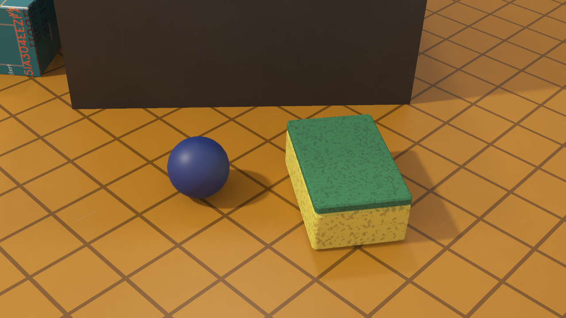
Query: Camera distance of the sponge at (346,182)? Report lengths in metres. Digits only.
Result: 0.428
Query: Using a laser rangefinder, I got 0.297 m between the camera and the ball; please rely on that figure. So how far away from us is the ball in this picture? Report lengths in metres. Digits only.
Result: 0.297
